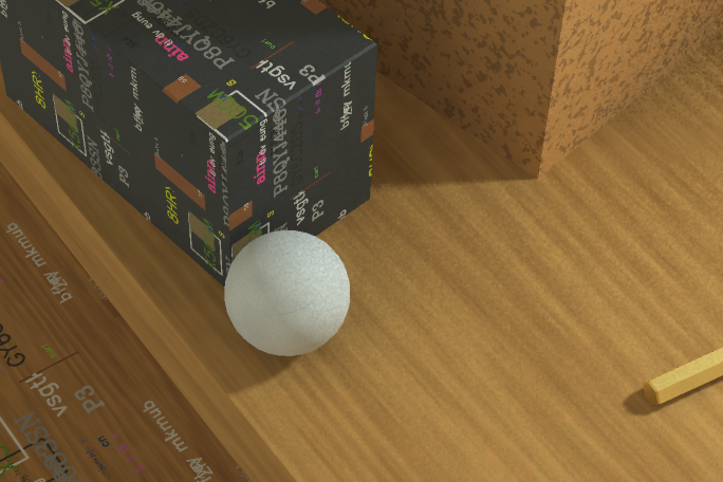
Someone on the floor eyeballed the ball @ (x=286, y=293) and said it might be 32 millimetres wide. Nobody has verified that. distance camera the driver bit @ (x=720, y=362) Approximately 571 millimetres
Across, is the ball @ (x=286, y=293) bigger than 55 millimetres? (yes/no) No
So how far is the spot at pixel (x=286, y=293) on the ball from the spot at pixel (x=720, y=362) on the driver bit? Approximately 139 millimetres
